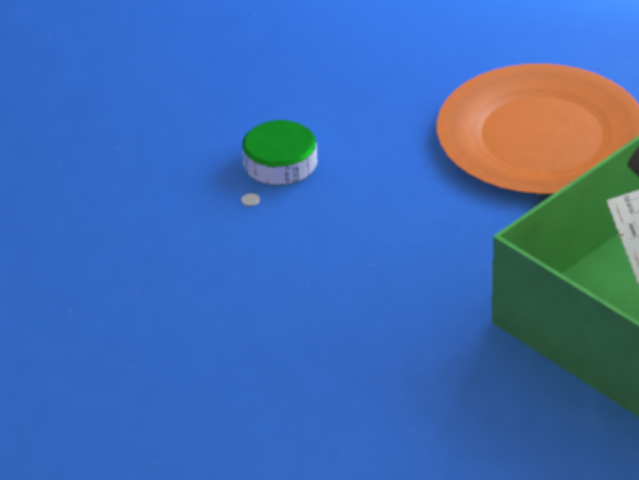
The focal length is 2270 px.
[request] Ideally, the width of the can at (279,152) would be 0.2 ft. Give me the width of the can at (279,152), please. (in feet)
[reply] About 0.3 ft
